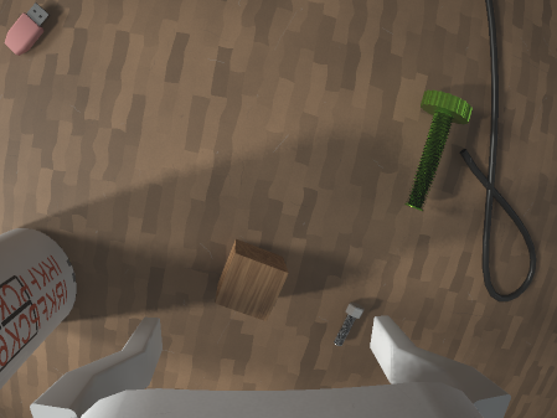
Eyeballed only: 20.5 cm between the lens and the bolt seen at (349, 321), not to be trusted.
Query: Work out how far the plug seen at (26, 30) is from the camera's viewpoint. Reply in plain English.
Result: 17.8 cm from the camera.
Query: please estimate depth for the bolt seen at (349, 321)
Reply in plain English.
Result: Depth: 22.6 cm.
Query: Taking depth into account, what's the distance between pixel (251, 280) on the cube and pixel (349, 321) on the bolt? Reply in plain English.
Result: Around 7.2 cm.
